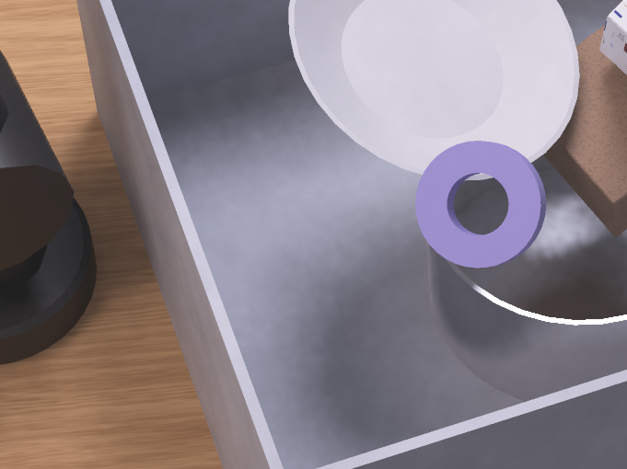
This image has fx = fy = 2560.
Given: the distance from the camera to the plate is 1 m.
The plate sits 1 m from the camera.
